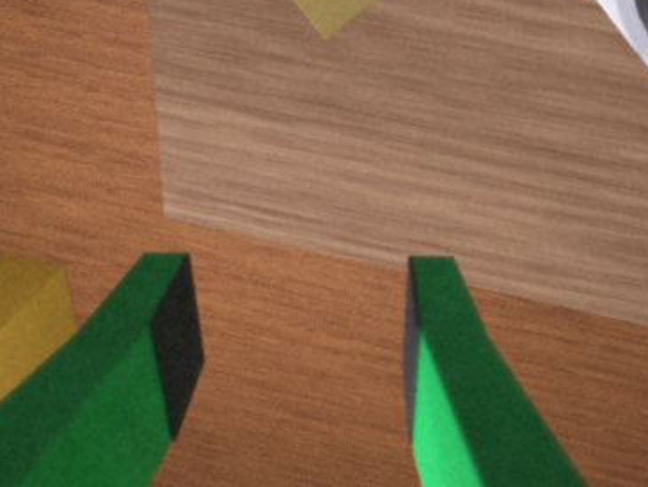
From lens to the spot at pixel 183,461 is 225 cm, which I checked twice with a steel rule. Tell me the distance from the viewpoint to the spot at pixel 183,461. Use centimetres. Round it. 225 cm
